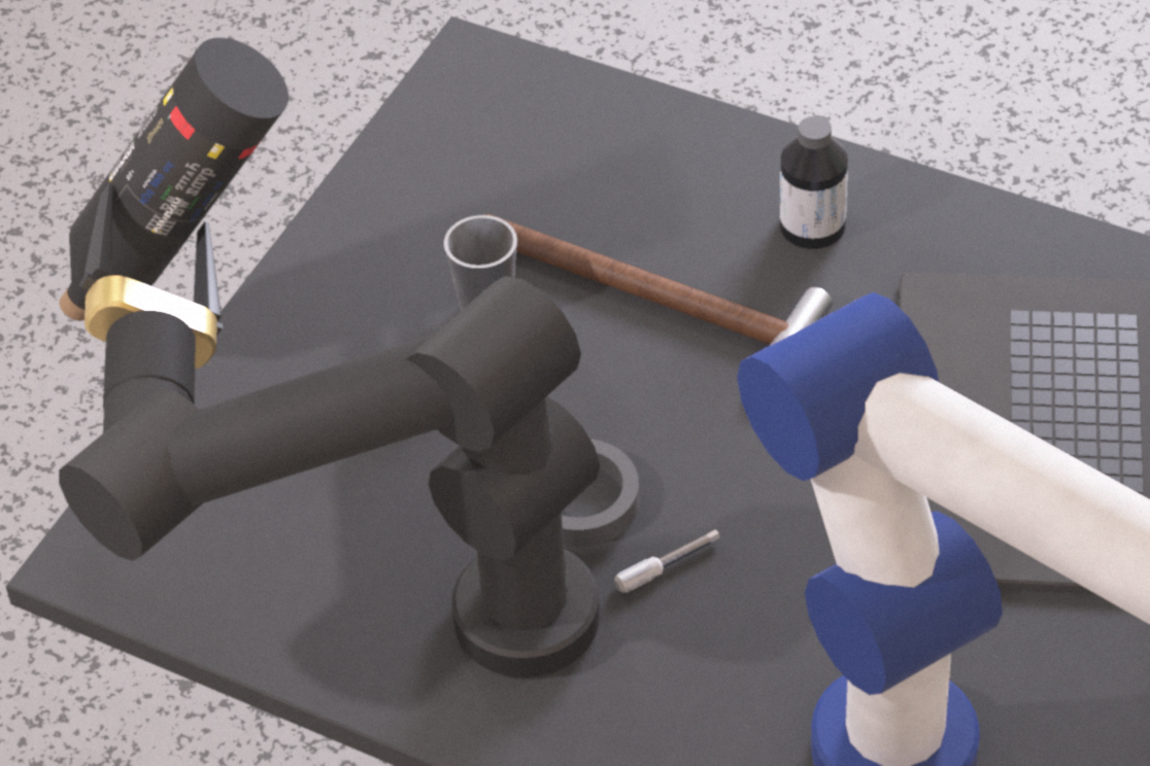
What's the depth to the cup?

It's roughly 285 cm from the lens.

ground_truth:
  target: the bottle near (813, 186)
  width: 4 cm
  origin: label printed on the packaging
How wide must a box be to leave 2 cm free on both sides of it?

It works out to 8 cm.

